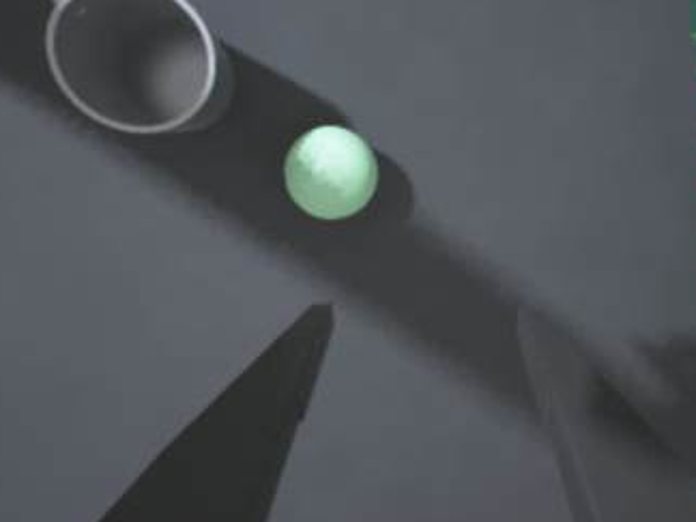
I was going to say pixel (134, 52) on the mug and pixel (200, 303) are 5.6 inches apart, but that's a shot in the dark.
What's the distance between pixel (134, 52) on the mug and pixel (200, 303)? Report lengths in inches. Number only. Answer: 7.4
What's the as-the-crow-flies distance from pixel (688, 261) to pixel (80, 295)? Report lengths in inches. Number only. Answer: 21.8
